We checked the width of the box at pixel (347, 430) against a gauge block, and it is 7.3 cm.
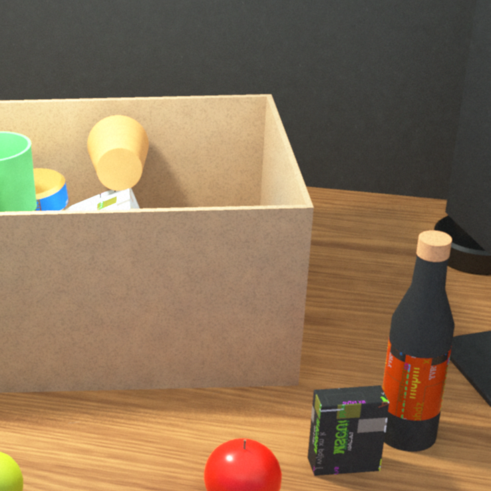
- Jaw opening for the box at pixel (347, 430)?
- 7.3 cm
